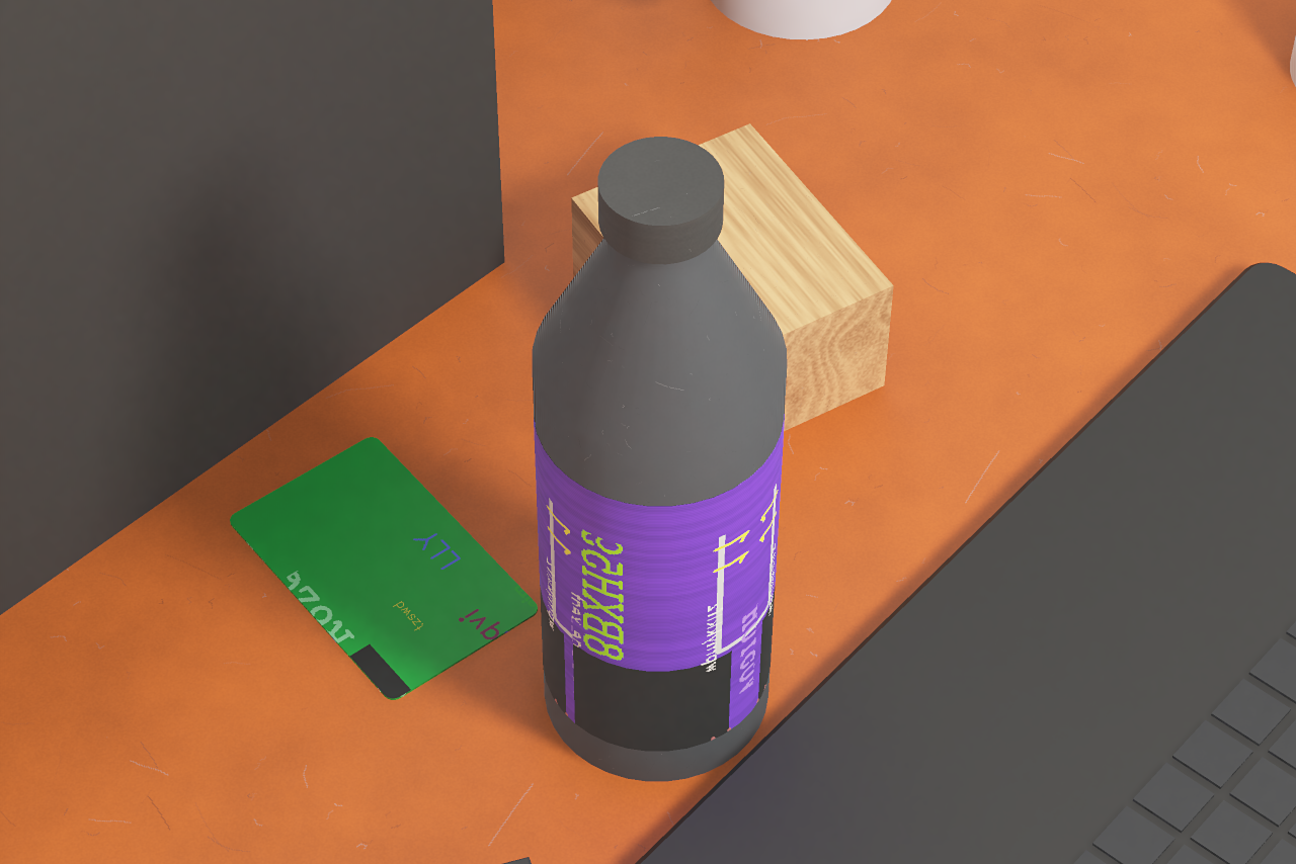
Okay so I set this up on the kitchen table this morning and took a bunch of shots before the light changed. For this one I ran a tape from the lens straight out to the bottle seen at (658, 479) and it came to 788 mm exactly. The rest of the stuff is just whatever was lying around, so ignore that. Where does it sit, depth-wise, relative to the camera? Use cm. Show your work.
Distance ≈ 78.8 cm (as stated)
So the depth is 78.8 cm.
